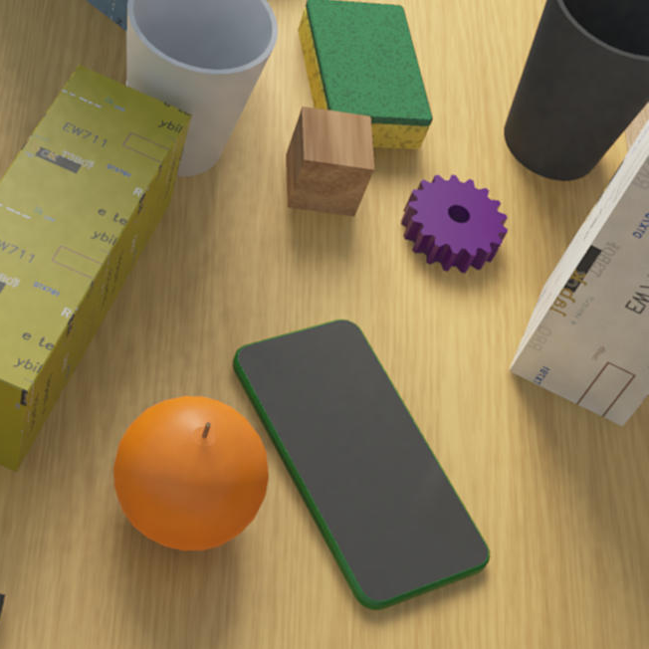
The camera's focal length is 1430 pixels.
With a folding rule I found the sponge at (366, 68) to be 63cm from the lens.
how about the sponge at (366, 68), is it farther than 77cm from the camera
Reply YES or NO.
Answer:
NO
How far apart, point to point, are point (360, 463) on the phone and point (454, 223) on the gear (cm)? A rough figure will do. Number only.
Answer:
13
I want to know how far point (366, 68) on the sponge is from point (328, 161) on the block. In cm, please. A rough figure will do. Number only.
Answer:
7
